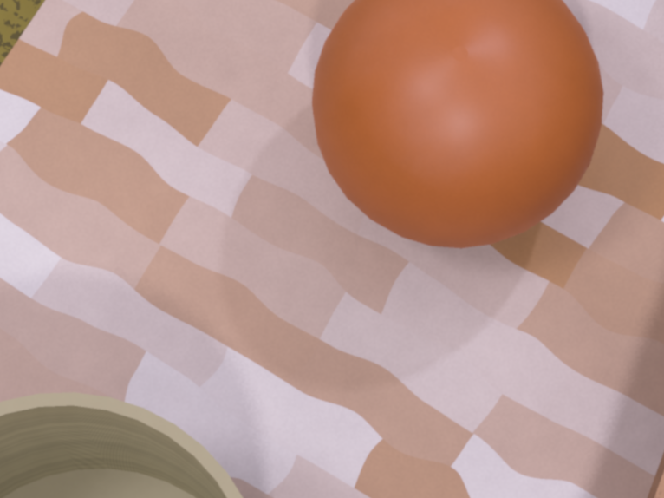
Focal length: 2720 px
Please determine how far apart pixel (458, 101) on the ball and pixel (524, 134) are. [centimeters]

1.8 centimetres

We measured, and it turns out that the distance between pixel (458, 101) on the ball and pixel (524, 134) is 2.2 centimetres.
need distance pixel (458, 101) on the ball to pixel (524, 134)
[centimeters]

2.2 centimetres

